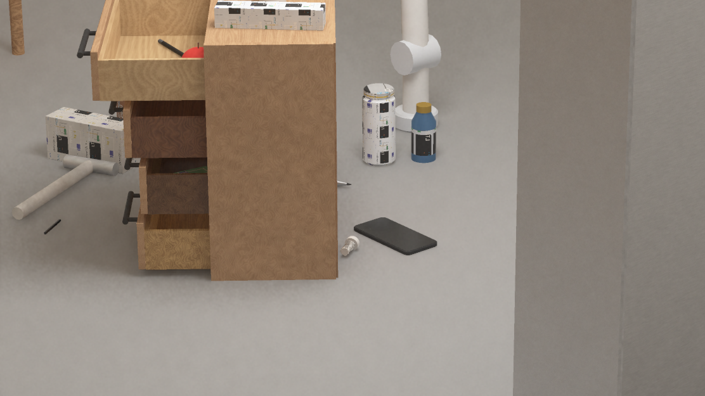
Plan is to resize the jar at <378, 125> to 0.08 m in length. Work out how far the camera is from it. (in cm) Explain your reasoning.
True size ~ 16.2 cm
Edges: (378, 83), (378, 165)
Apparent size = 165 - 83 = 82 px
Focal length ~ 2320 px
Depth = focal length * true size / apparent size = 2320 * 16.2 / 82 = 458.3 cm
